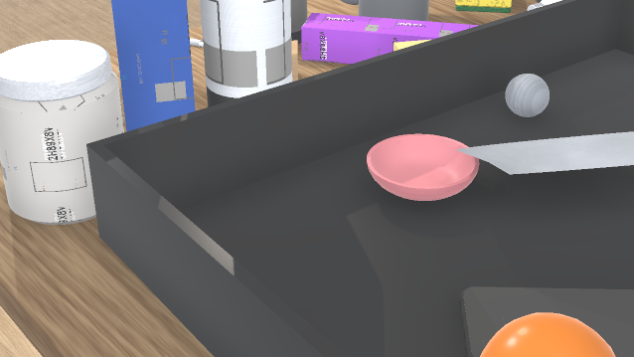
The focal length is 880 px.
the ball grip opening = 3.8 centimetres
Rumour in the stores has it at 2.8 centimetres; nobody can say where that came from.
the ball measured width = 3.8 centimetres
